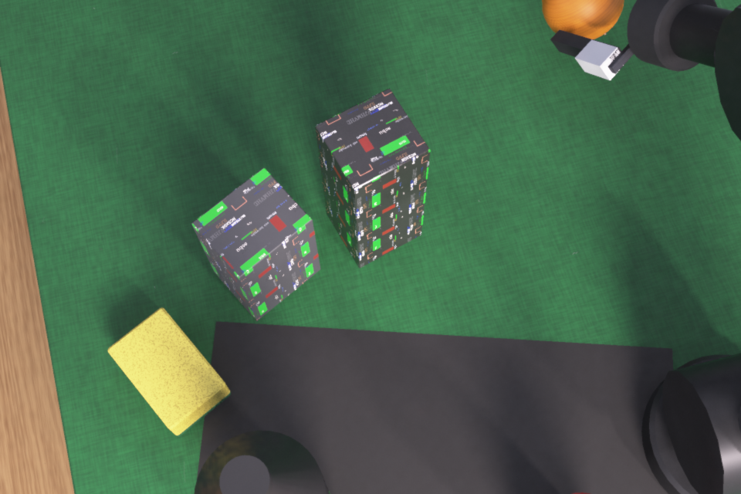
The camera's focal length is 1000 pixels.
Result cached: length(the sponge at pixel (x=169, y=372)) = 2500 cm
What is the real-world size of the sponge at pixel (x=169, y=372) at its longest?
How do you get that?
2500 cm can't be right, so I'll go by the picture.
Depth: about 90.7 cm
Edge pixels: (134, 328), (204, 415)
Apparent size = sqrt((204 - 134)^2 + (415 - 328)^2) = 112 px
Real size = depth * apparent size / focal length = 90.7 * 112 / 1000 = 10.2 cm
